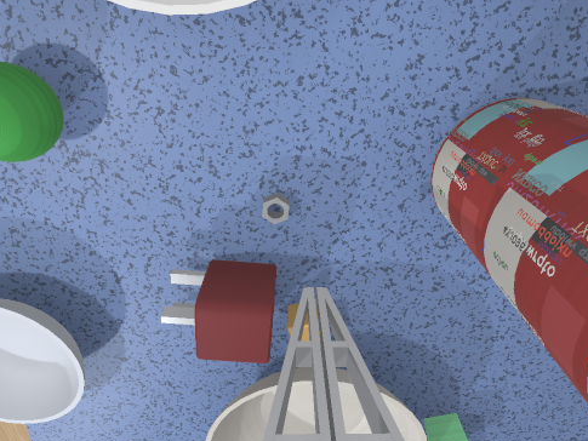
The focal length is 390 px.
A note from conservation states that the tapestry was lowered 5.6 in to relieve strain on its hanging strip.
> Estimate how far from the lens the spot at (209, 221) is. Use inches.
7.9 in or so.
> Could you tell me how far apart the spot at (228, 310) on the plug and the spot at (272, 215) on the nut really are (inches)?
My estimate is 2 in.
